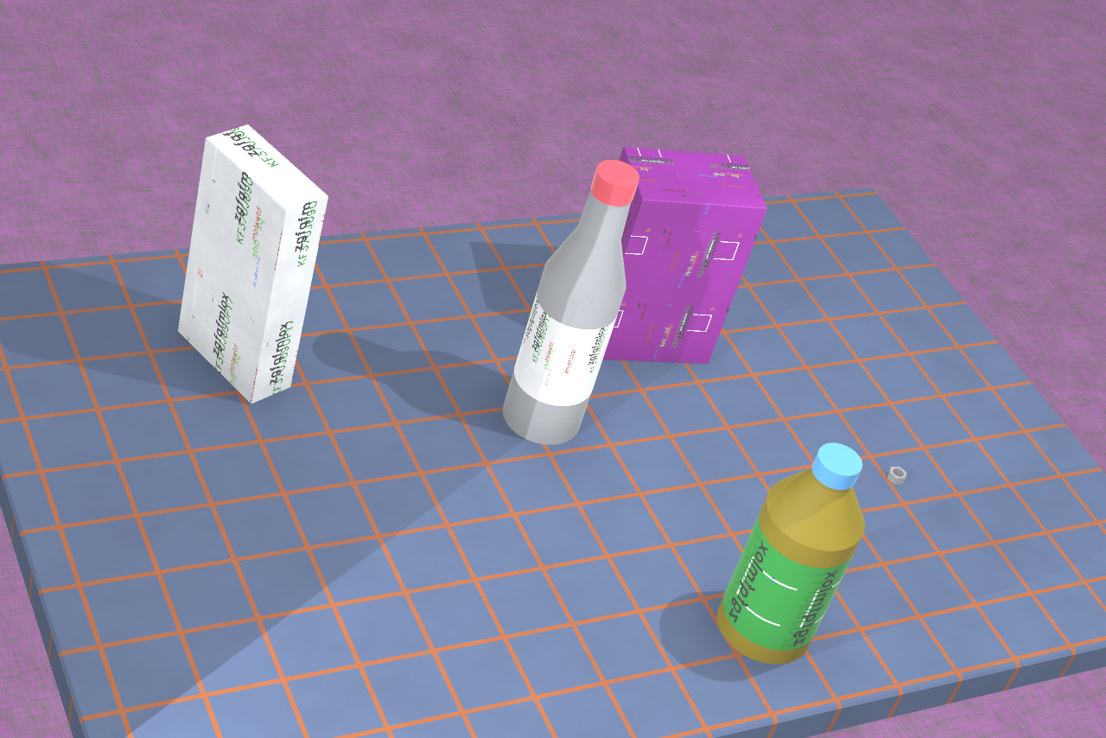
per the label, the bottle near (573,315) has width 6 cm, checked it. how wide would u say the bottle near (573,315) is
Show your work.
Real size = 6.0 cm (as stated)
No estimate is needed, so the answer is 6.0 cm.
